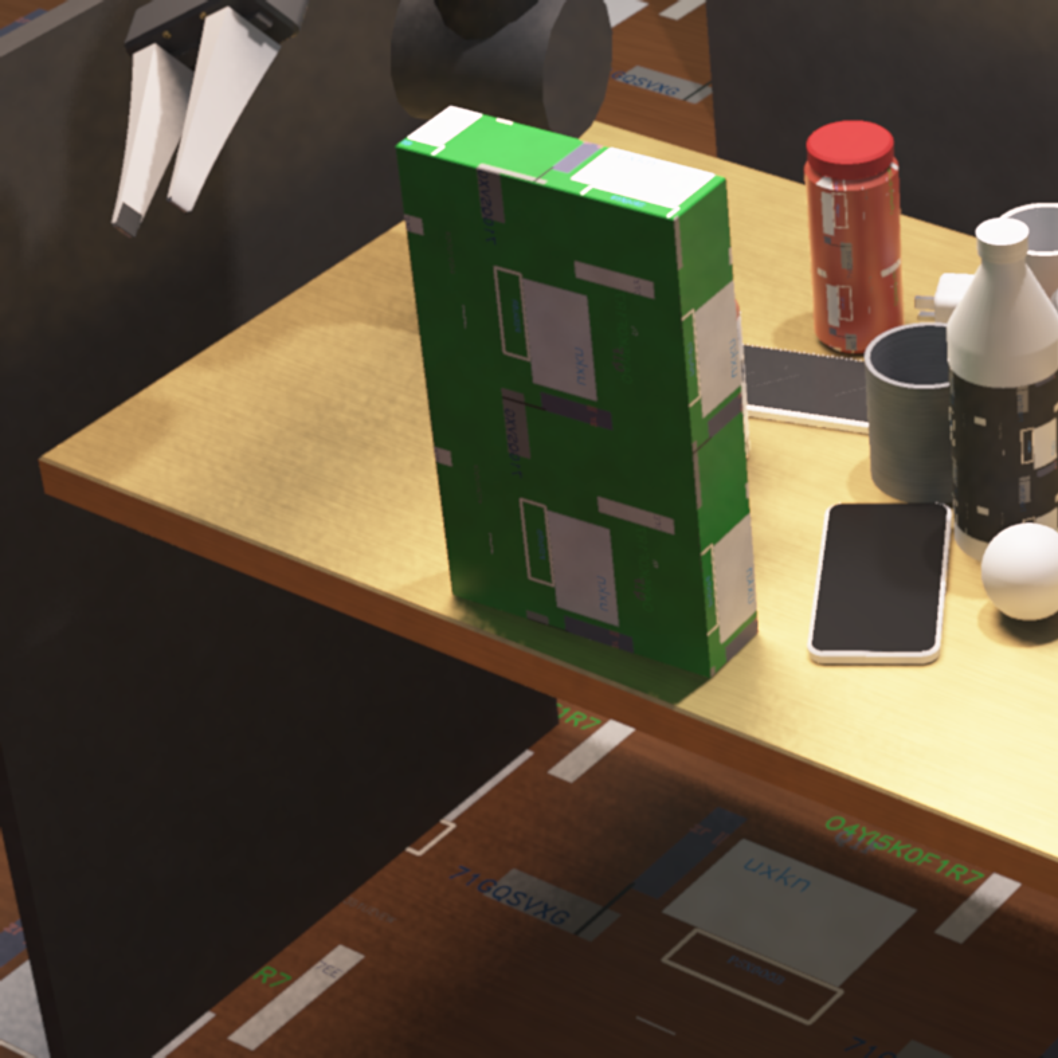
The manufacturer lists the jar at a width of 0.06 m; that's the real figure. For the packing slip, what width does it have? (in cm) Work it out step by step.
Physical span = 6.0 cm (from the question)
There's nothing to calculate: the width is 6.0 cm.
